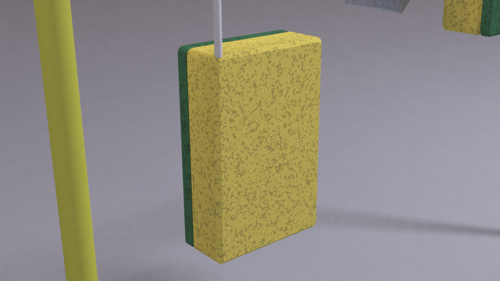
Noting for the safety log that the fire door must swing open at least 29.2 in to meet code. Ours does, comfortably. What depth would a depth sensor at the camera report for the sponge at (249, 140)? 11.9 in.
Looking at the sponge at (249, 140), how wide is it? 2.6 in.
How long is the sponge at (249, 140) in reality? 4 in.
